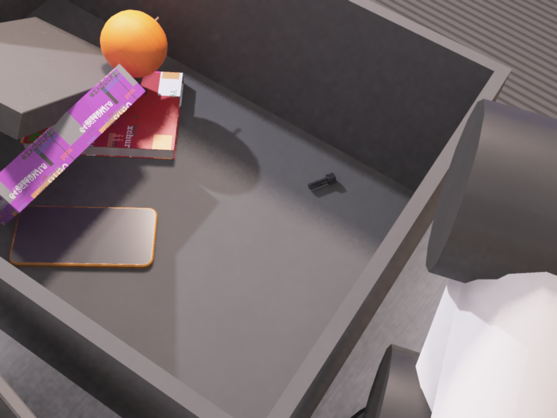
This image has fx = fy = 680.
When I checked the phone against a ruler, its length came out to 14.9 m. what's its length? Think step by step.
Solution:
14.9 m can't be right, so I'll go by the picture.
Distance from the camera ≈ 72.5 cm
Endpoints: (13, 236), (155, 238)
Size in pixels = √((155 - 13)² + (238 - 236)²) = 142 px
Physical size = distance from the camera · size in pixels / focal length = 72.5 · 142 / 680 = 15.1 cm
